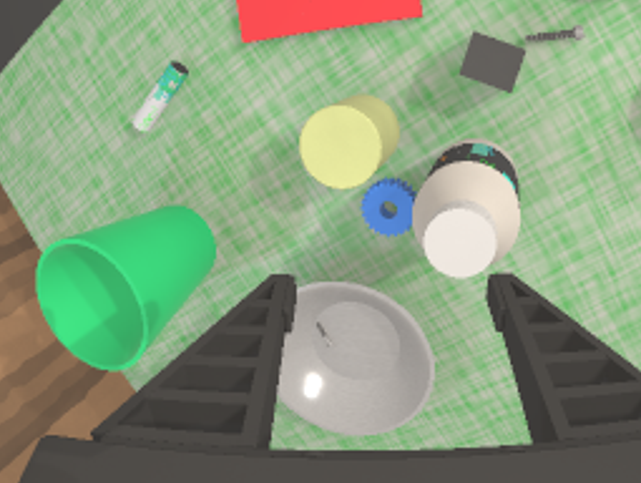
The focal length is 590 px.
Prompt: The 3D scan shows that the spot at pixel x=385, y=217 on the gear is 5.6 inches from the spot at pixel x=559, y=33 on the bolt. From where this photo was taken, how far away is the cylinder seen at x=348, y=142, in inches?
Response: 11.3

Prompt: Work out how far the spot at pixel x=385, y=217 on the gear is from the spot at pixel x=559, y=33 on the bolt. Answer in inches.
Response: 5.6

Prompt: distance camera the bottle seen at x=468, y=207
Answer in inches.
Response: 9.1

